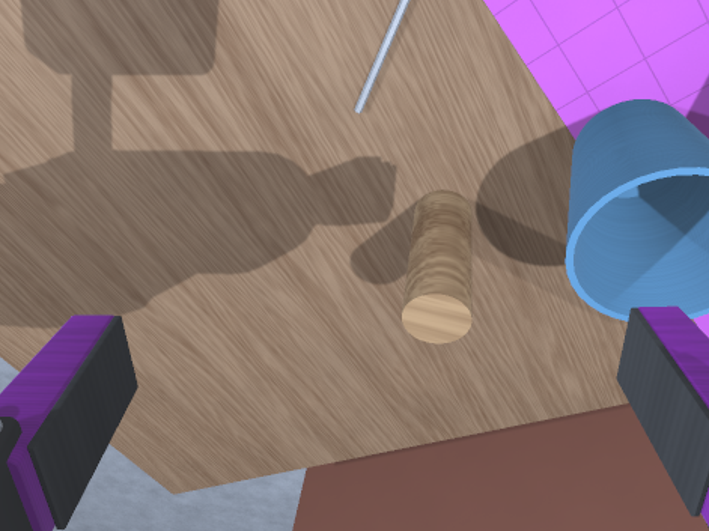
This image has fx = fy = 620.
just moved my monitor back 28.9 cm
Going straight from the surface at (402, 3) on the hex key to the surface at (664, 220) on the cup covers 15.5 cm.
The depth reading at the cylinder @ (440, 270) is 27.3 cm.
